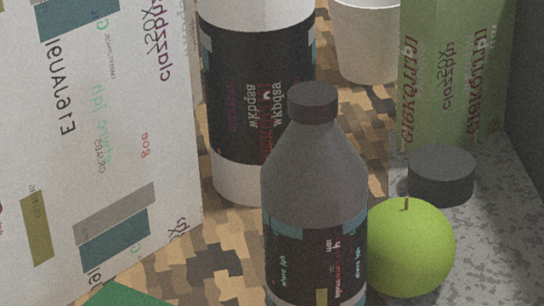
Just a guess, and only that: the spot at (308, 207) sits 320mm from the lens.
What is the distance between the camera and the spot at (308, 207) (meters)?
0.612
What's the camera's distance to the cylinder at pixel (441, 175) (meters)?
0.807
